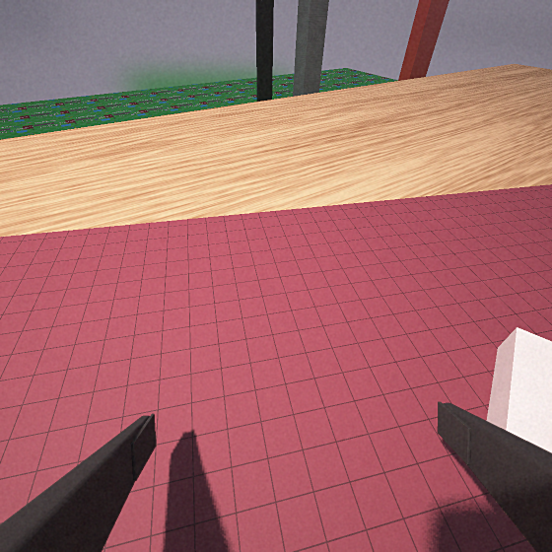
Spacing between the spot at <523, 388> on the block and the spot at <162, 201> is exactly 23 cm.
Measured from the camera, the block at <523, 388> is 11 cm away.
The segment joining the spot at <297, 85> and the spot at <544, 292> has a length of 191 cm.
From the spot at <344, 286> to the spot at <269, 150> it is 20 cm.
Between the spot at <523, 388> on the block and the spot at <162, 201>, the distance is 23 cm.
